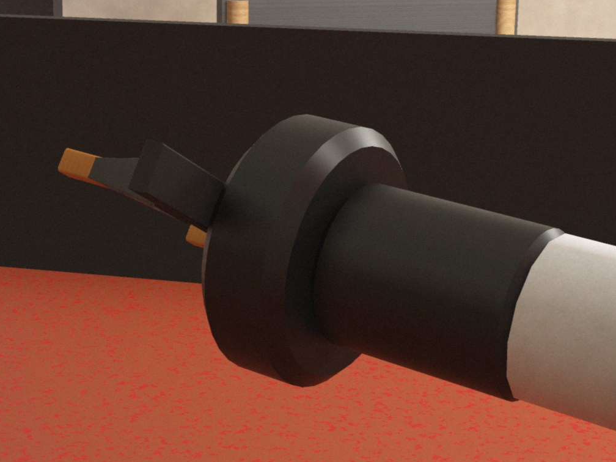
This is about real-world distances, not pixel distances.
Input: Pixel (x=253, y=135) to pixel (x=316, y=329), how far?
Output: Around 0.744 metres.
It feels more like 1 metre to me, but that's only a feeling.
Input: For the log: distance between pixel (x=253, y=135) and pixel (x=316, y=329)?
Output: It comes to 0.744 metres.
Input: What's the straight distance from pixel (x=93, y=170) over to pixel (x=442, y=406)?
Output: Roughly 0.446 metres in a straight line.
